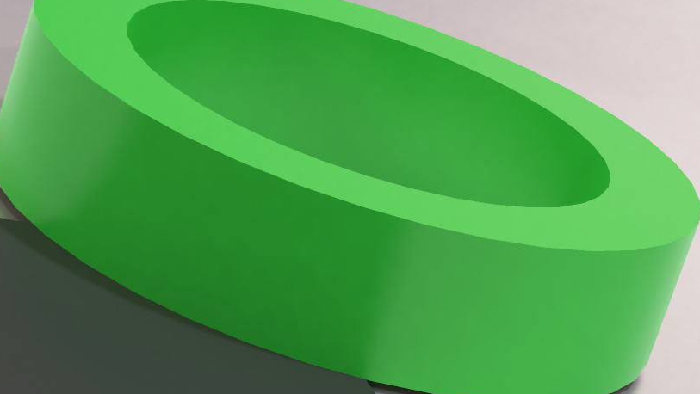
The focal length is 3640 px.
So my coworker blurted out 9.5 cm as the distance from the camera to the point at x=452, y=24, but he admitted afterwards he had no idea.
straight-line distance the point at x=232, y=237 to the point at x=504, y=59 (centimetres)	10.4
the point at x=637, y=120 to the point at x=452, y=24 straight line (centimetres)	4.5
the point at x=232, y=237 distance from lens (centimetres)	50
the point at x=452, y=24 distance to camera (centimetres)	70.5
